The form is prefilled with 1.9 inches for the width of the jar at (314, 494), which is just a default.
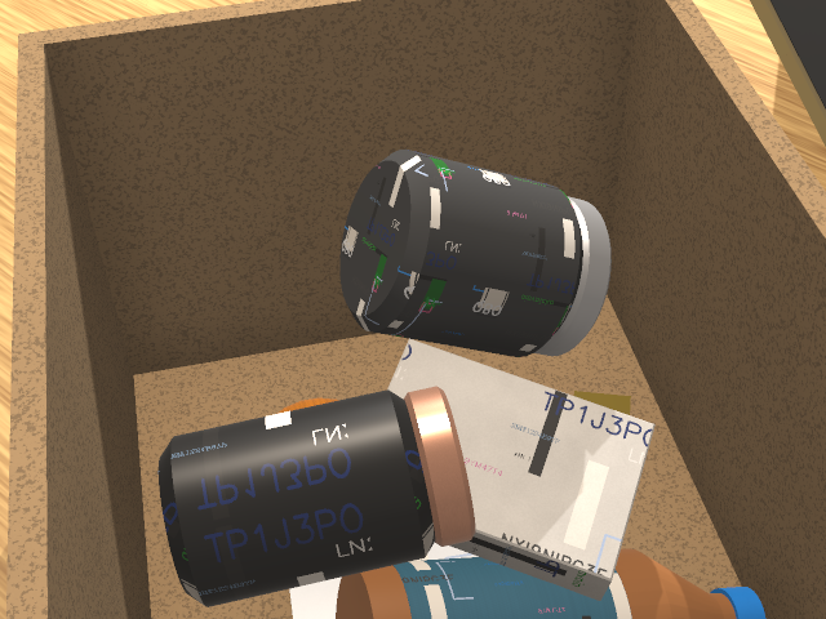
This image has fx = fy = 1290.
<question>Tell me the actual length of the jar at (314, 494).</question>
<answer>4.2 inches</answer>
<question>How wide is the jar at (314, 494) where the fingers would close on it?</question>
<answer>2.4 inches</answer>
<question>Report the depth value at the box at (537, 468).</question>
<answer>20.7 inches</answer>
